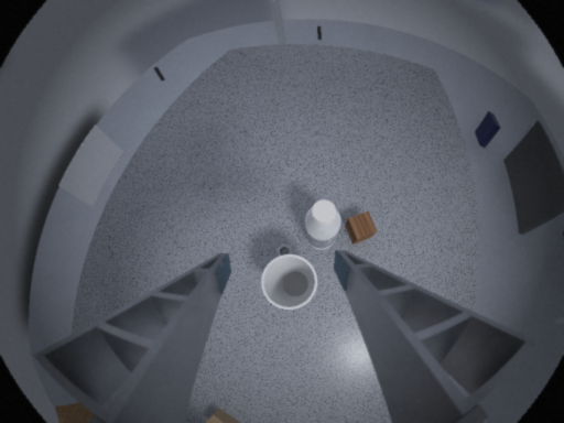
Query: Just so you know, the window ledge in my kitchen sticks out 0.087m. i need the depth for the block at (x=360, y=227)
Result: 0.301m
